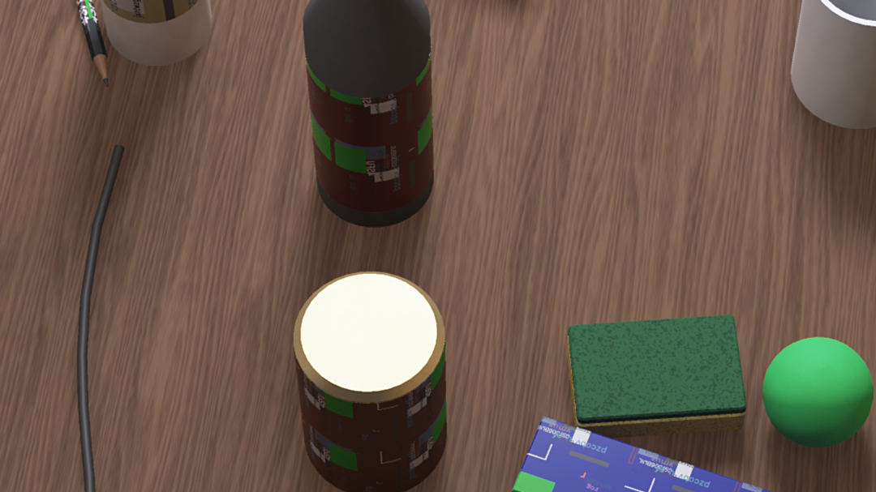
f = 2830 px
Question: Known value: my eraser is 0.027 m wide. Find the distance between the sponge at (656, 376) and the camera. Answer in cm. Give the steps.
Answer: Real size ≈ 6.1 cm
Opposite edges: (652, 319), (660, 434)
Apparent size = √((660 - 652)² + (434 - 319)²) = 115 px
Depth = focal length · real size / apparent size = 2830 · 6.1 / 115 = 150.1 cm
